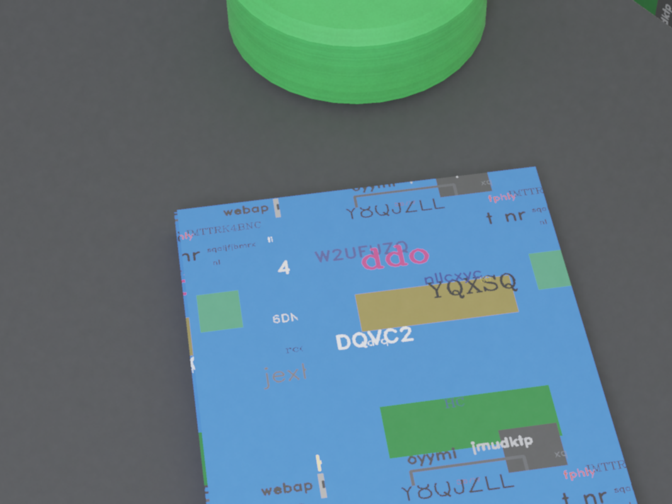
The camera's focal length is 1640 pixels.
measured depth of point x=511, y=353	48.8 centimetres
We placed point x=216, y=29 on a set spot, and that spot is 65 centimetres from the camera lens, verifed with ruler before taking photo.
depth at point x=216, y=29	65 centimetres
